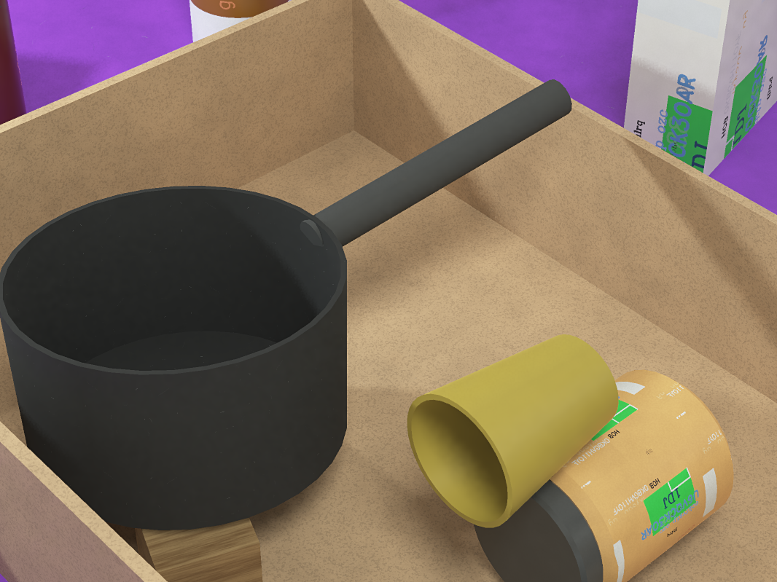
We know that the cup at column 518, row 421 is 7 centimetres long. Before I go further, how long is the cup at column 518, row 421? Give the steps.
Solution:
Physical size: about 7.0 cm (given)
Answer: 7.0 cm
